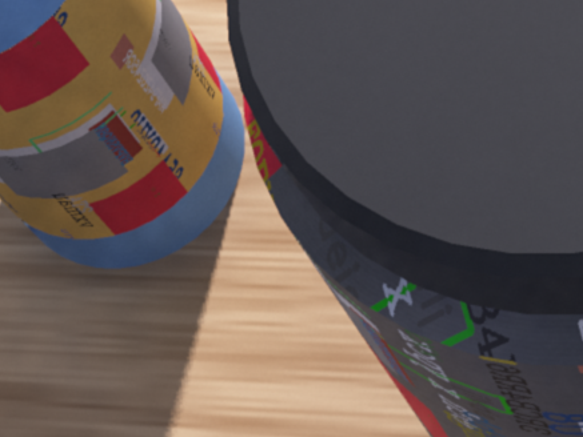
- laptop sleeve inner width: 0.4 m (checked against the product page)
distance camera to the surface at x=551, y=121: 0.21 m.
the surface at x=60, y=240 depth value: 0.38 m.
